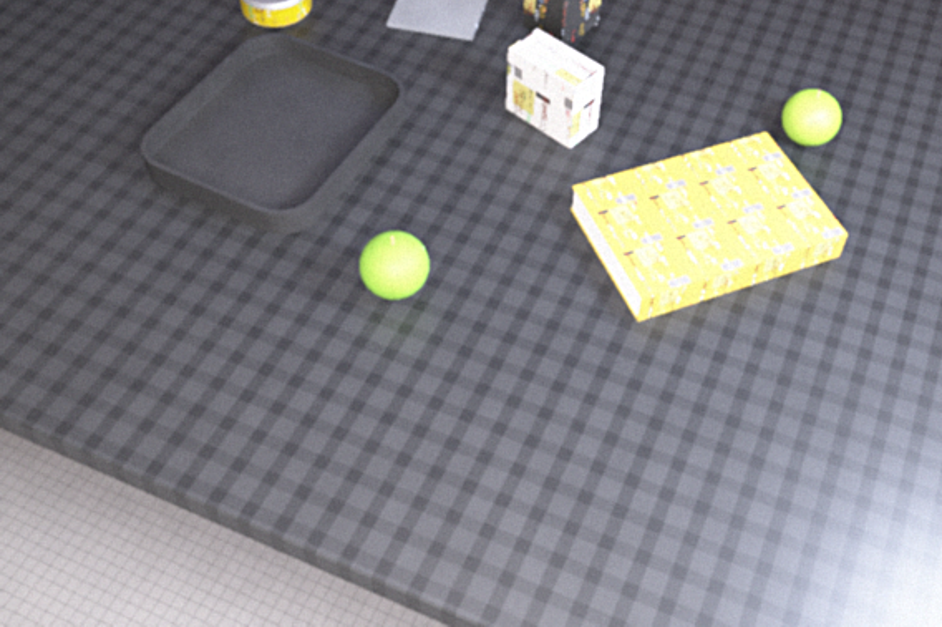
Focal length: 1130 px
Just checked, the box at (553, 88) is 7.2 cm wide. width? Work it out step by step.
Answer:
Actual size = 7.2 cm (your figure)
So the width is 7.2 cm.
